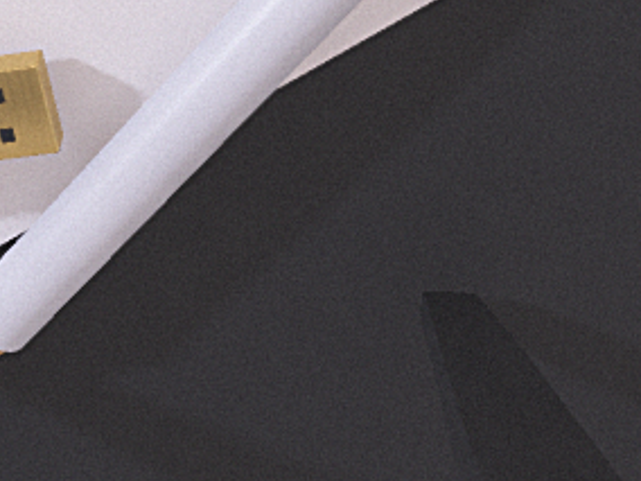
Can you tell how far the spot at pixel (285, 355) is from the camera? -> 17.2 cm
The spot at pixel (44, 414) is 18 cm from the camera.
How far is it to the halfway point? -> 9 cm
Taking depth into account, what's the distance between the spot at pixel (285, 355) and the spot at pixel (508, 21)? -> 5.8 cm
